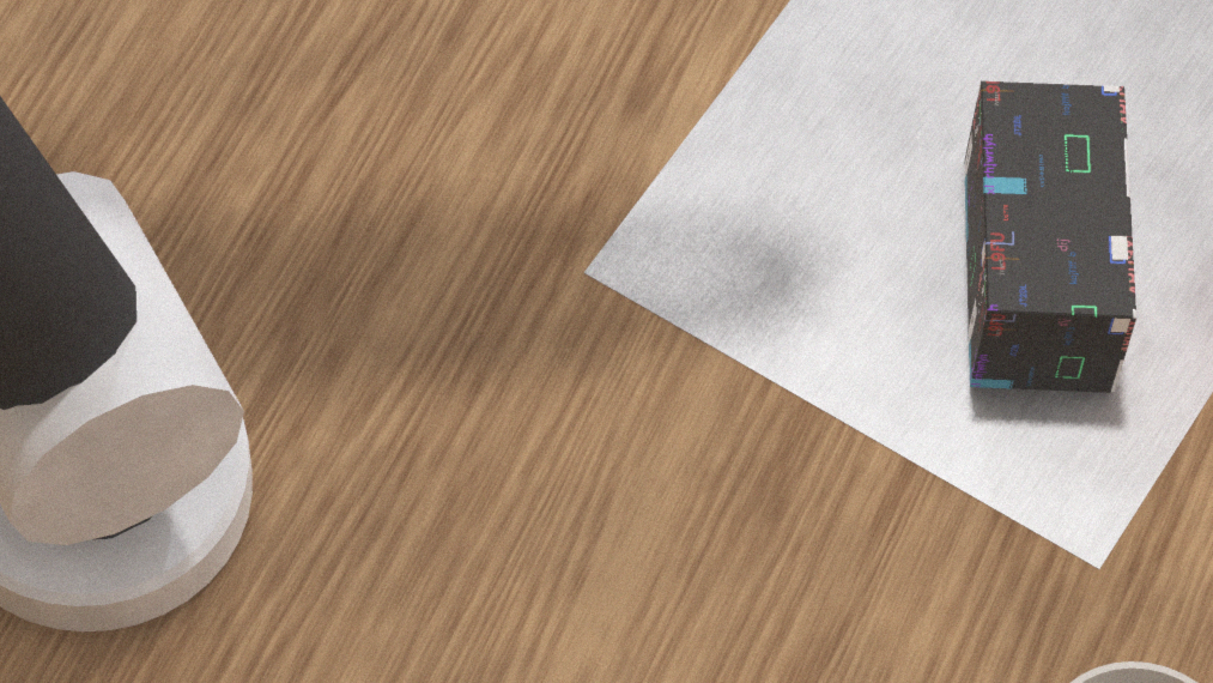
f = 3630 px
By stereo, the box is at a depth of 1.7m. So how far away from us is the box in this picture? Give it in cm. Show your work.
Depth ≈ 170.0 cm (from the question)
No estimate is needed, so the answer is 170.0 cm.
